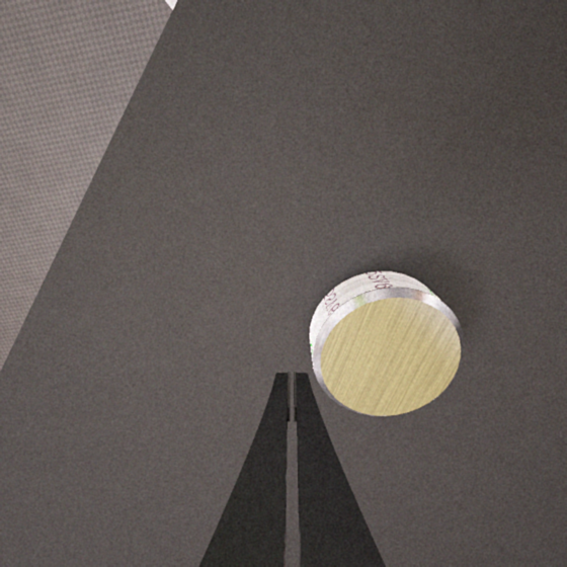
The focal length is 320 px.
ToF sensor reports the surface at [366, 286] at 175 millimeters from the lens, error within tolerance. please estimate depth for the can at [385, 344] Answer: 174 millimeters.
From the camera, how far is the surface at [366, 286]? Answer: 175 millimeters.
